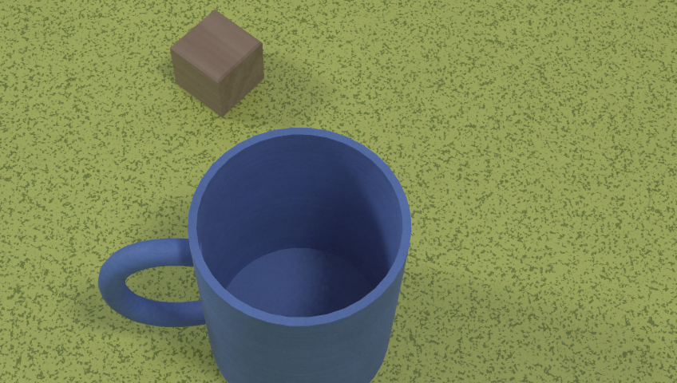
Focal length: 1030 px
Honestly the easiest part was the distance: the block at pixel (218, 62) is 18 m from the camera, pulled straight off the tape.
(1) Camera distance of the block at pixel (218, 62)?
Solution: About 18.3 inches, going by the photo. Is 18 m a typo?
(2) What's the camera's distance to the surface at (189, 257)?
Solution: 14.2 inches.
